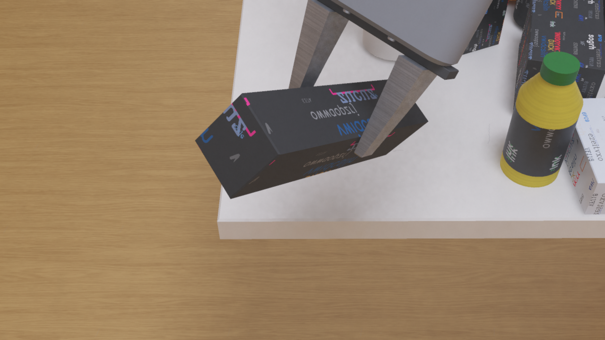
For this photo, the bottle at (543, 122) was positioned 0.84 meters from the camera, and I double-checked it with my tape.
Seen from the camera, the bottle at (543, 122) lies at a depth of 0.84 meters.
